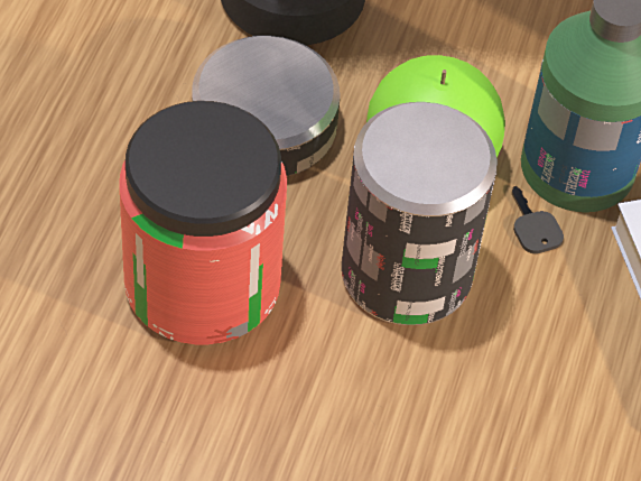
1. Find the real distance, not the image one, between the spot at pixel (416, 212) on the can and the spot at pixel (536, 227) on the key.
about 14.8 cm
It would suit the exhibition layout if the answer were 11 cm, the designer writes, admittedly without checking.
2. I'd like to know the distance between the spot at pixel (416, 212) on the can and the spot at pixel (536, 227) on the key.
about 14.8 cm
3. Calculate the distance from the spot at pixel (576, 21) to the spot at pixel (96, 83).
about 29.1 cm
